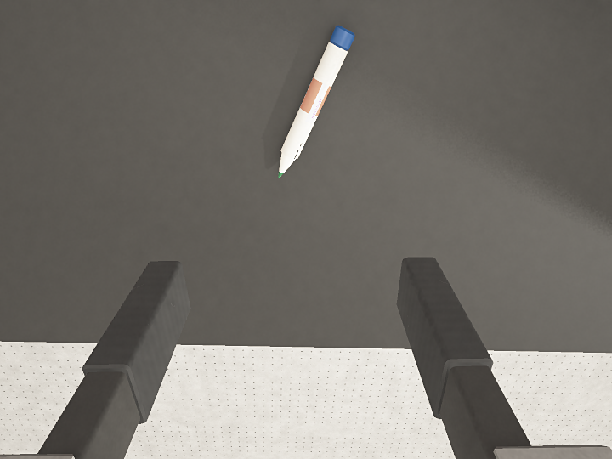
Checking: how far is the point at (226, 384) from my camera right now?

147.6 centimetres

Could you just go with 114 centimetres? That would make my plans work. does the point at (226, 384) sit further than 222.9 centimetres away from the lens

no

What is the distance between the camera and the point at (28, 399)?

149.7 centimetres

